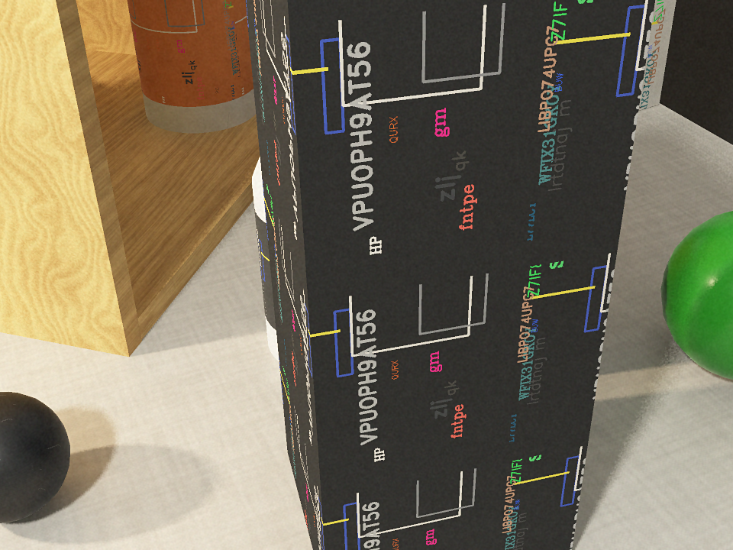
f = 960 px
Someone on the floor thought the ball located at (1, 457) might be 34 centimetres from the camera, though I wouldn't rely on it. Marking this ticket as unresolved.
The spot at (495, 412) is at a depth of 24.4 centimetres.
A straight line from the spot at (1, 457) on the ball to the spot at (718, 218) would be 24.7 centimetres long.
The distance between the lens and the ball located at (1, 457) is 27.9 centimetres.
